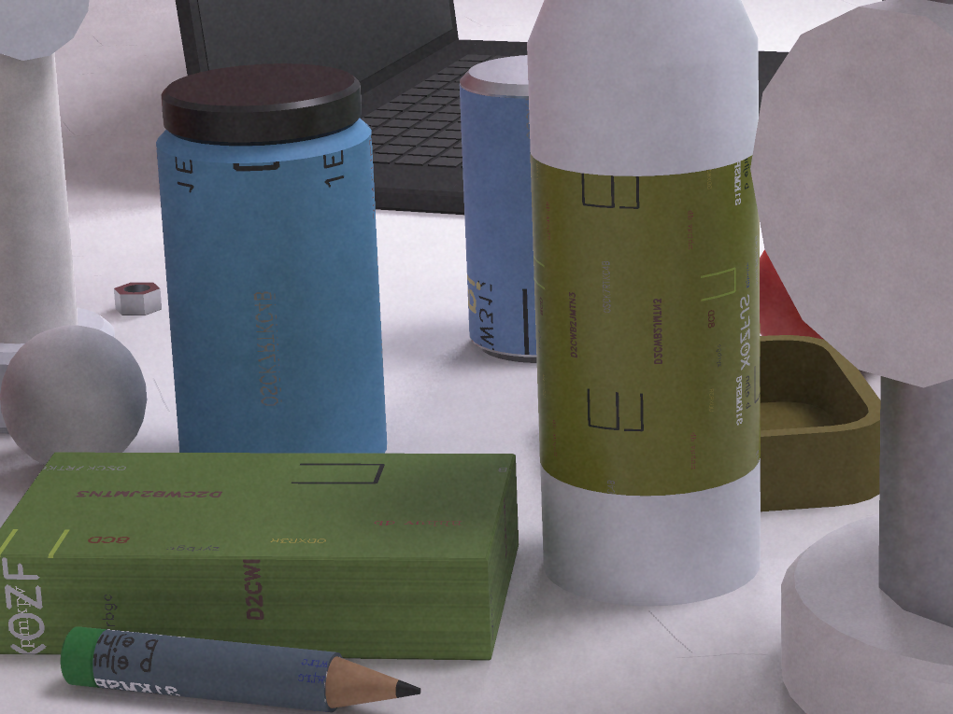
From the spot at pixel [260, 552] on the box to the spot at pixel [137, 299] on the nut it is 39 centimeters.
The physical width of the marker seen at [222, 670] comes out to 1.8 centimeters.
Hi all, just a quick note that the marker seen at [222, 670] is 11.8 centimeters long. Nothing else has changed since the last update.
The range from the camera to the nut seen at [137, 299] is 126 centimeters.
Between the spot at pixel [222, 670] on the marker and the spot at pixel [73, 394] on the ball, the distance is 21.3 centimeters.
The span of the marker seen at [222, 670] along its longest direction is 11.8 centimeters.
